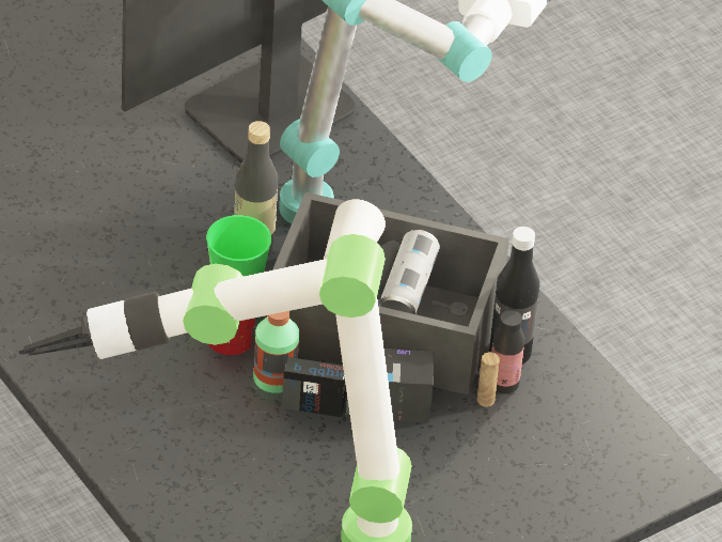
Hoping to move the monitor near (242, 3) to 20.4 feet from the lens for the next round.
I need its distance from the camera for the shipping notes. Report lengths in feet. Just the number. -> 18
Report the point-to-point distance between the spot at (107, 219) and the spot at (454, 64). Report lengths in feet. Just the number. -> 1.9
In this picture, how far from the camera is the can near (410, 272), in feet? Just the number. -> 17.3
